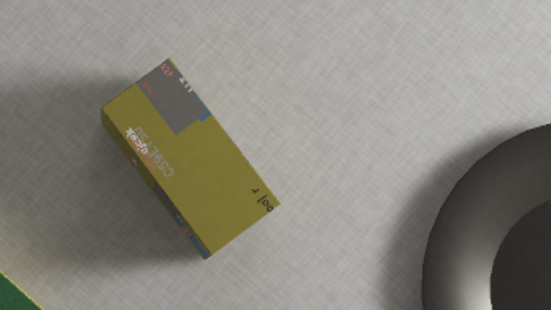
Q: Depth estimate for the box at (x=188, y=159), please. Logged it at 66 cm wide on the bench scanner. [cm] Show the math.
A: 66 cm can't be right, so I'll go by the picture.
Real size ≈ 6.6 cm
Opposite edges: (150, 186), (224, 130)
Size in the image = √((224 − 150)² + (186 − 130)²) = 93 px
Focal length ≈ 1170 px
Distance = focal length × real size / size in the image = 1170 × 6.6 / 93 = 83.0 cm
